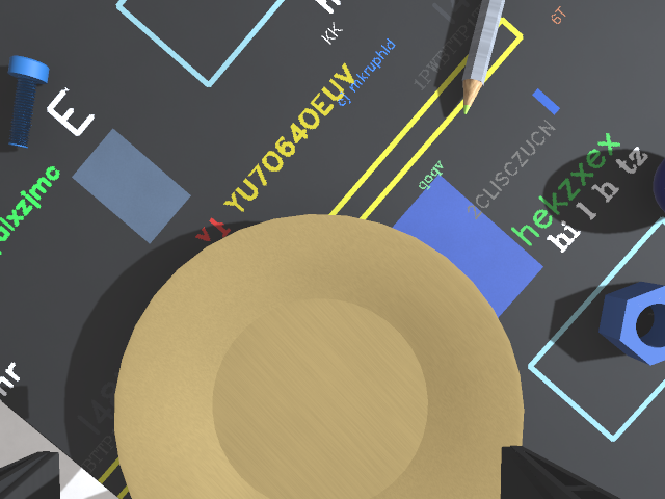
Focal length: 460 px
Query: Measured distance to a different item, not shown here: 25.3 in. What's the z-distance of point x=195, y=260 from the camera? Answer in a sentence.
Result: The camera is 8.1 in from point x=195, y=260.
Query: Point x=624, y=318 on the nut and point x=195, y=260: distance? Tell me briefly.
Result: Approximately 7.7 in.
